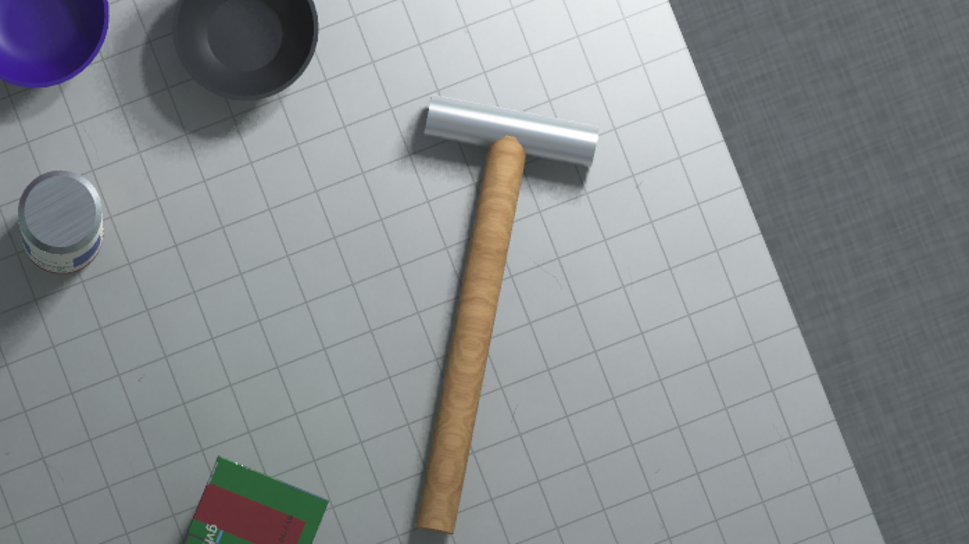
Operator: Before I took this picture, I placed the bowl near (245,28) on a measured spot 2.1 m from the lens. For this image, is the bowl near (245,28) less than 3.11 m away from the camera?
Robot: yes
